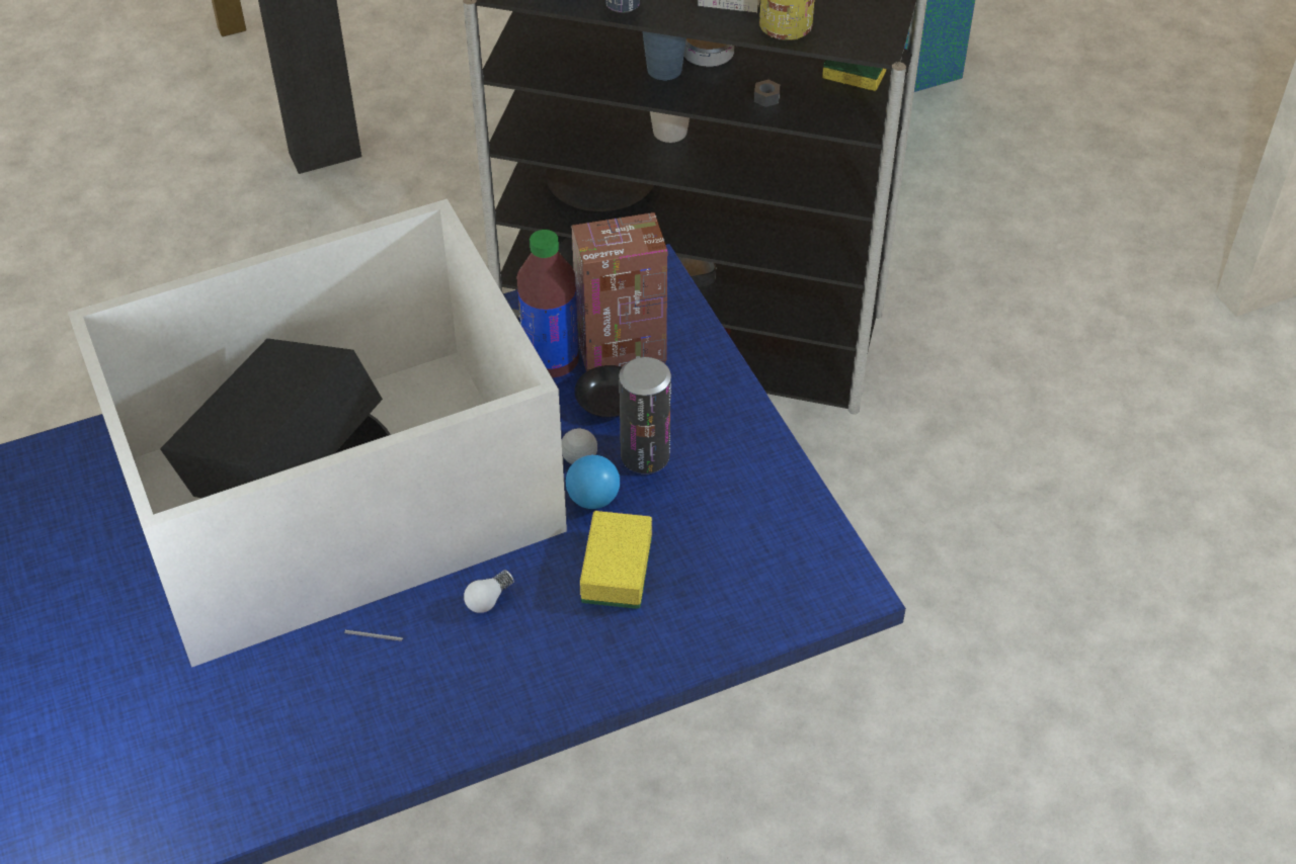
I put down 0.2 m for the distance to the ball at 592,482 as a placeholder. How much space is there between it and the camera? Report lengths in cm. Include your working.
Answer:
True span ≈ 5.5 cm
Edges: (566, 482), (619, 482)
Apparent span = 619 − 566 = 53 px
Focal length ≈ 1750 px
Depth = focal length × true span ÷ apparent span = 1750 × 5.5 ÷ 53 = 181.6 cm
